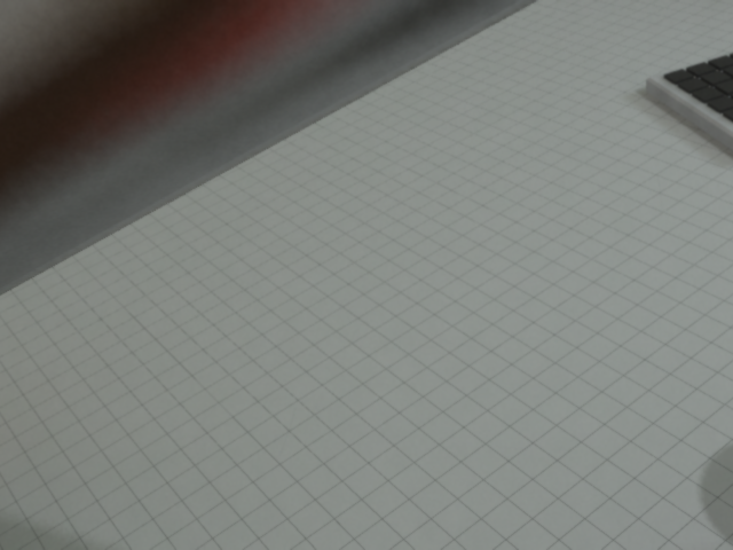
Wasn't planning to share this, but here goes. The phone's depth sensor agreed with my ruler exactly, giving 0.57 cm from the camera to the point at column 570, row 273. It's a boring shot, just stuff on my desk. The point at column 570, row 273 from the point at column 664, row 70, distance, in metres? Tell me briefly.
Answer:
About 0.279 meters, straight-line.
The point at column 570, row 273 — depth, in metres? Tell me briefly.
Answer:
About 0.571 meters, going by the photo. Is 0.57 cm a typo?
